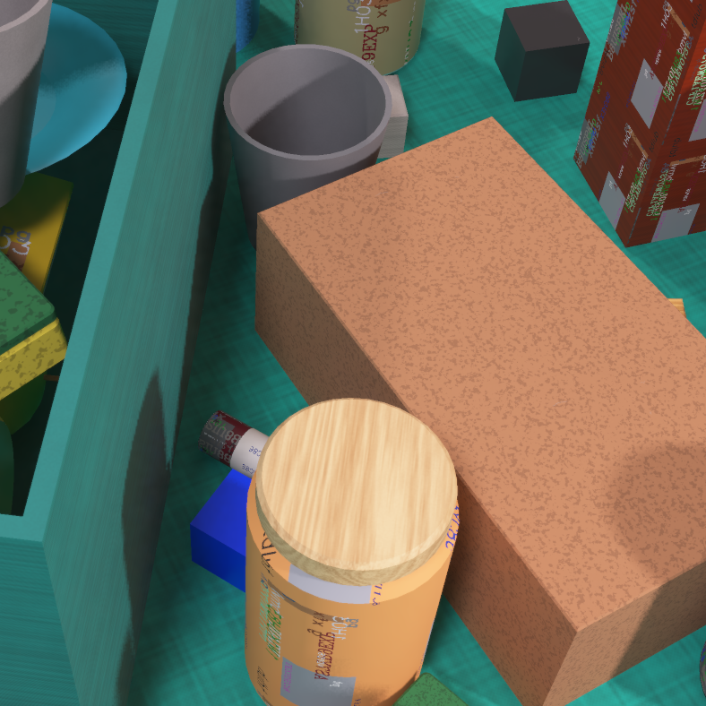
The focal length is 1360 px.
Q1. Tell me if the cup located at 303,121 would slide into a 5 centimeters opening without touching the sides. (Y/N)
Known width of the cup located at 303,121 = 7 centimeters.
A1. N

